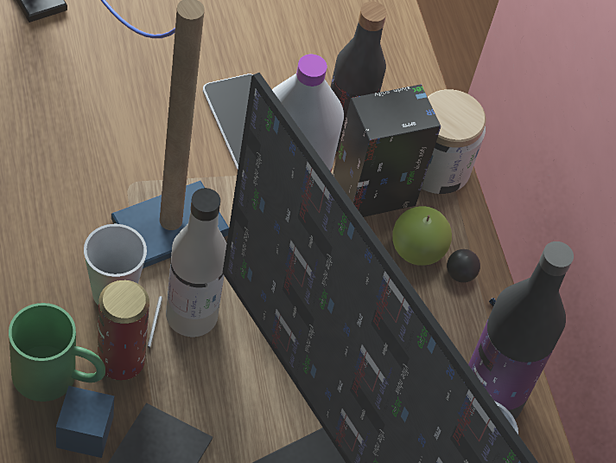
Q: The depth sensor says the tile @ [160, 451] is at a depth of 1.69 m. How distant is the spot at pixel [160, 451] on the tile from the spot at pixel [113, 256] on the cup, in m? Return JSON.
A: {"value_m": 0.24}
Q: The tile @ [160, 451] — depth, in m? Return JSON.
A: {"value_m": 1.69}
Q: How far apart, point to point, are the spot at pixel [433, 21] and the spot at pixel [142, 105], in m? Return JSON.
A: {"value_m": 1.33}
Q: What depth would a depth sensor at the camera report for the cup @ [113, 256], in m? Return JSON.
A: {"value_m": 1.78}
